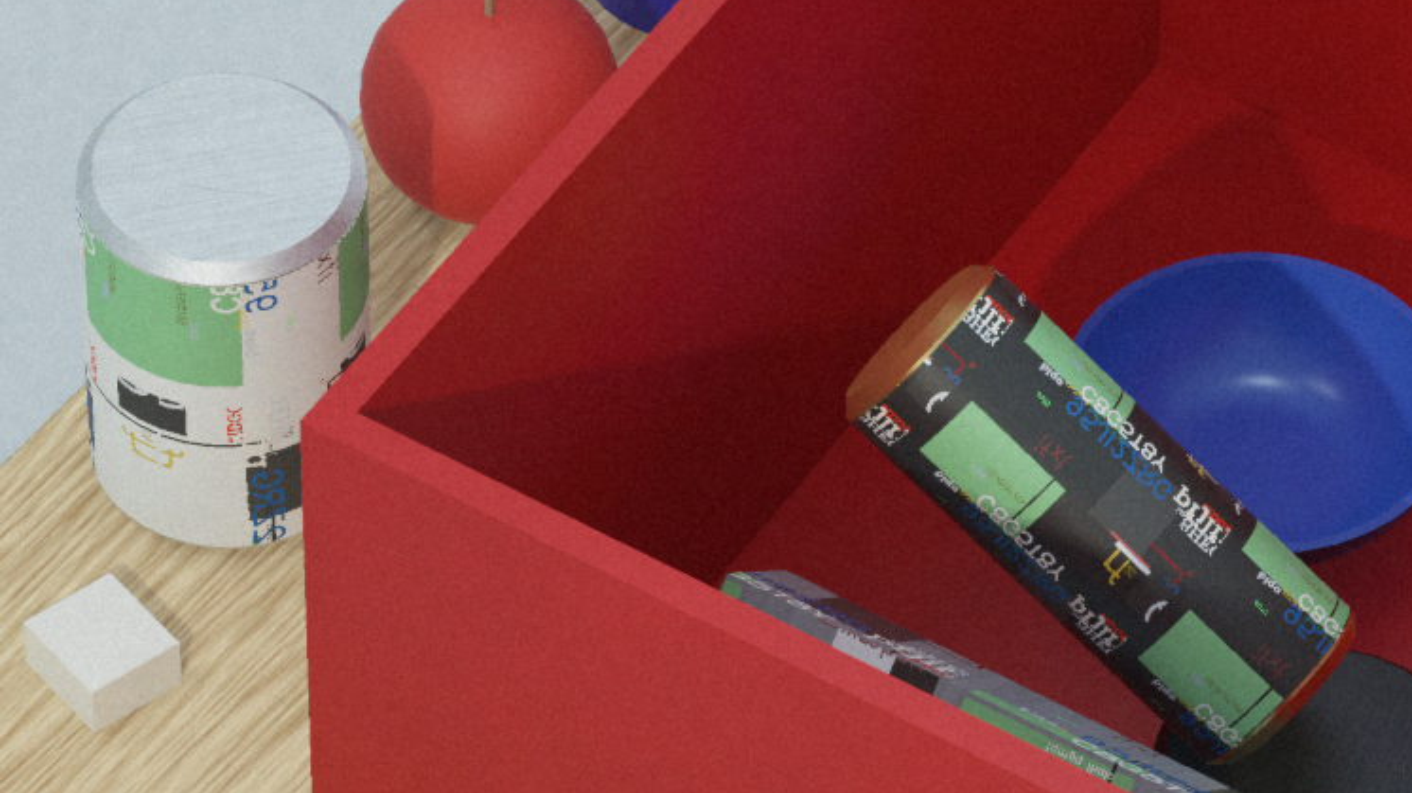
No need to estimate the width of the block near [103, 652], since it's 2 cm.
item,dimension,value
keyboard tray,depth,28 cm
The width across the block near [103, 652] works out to 2 cm.
